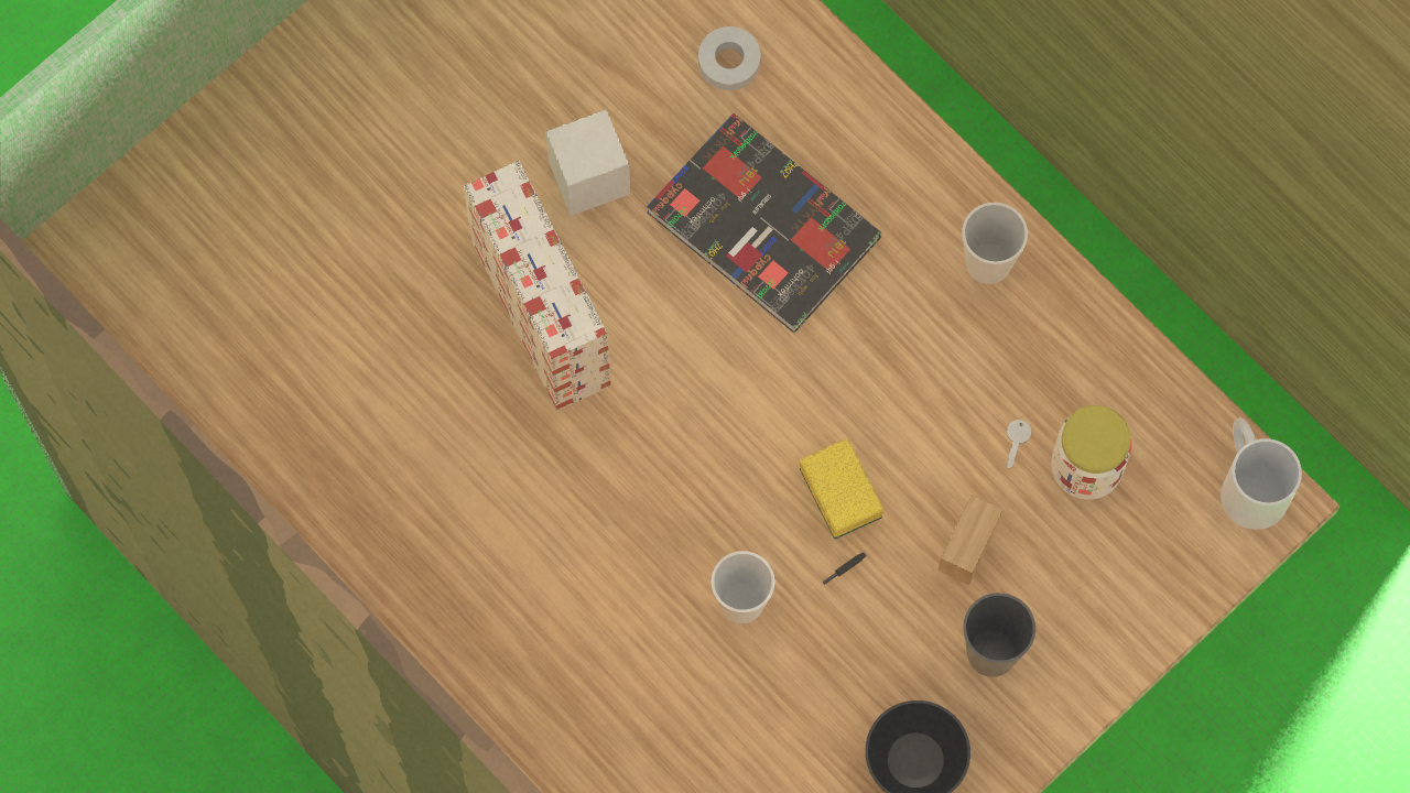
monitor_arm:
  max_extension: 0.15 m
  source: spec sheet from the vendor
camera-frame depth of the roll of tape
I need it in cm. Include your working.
Actual span ≈ 6.6 cm
Edges: (698, 58), (759, 58)
Apparent span = 759 - 698 = 61 px
Focal length ≈ 3930 px
Distance from the camera = focal length × actual span / apparent span = 3930 × 6.6 / 61 = 425.2 cm
